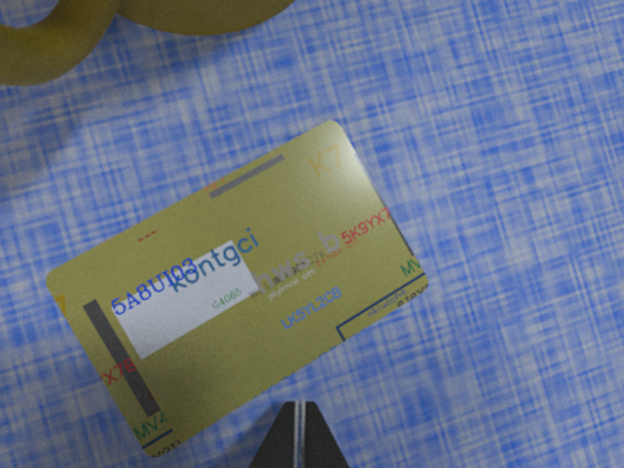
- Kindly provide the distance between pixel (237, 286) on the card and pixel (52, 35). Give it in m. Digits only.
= 0.068
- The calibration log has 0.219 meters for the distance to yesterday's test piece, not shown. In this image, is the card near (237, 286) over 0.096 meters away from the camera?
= yes
